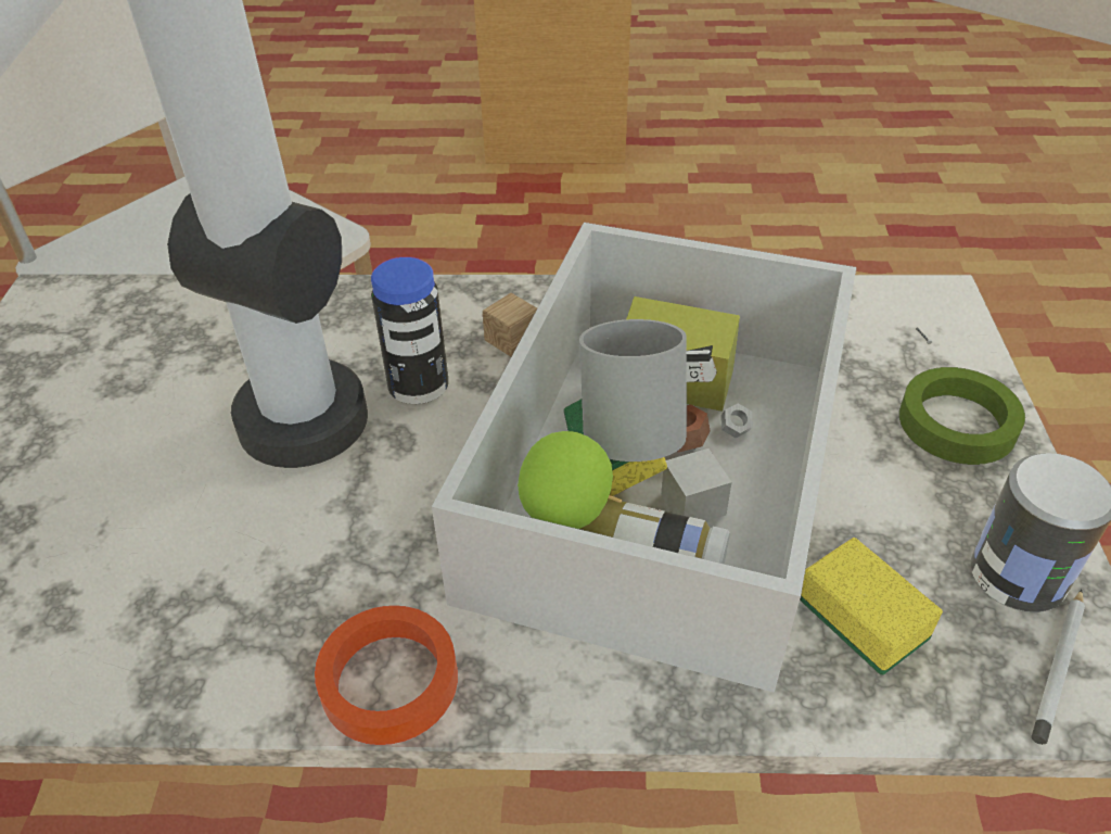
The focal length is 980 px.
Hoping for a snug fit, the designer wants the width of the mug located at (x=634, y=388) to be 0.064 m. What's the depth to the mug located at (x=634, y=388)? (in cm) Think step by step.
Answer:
Actual size ~ 7.9 cm
Endpoints: (582, 390), (685, 390)
Apparent size = 685 - 582 = 103 px
Distance from the camera = focal length * actual size / apparent size = 980 * 7.9 / 103 = 75.2 cm
